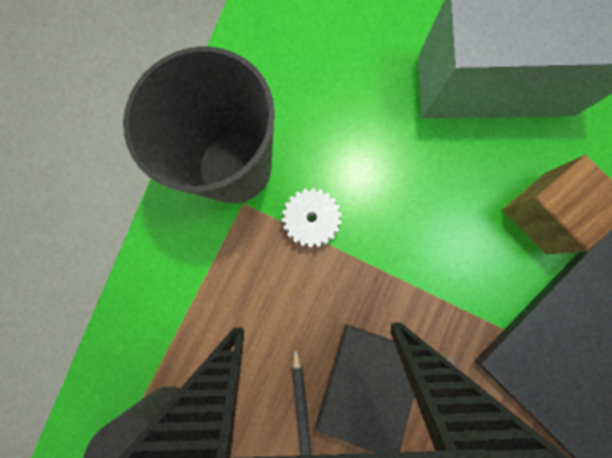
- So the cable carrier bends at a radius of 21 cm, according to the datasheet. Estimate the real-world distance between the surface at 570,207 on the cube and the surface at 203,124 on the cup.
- Approximately 24.2 cm
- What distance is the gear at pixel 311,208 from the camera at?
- Approximately 26.2 cm
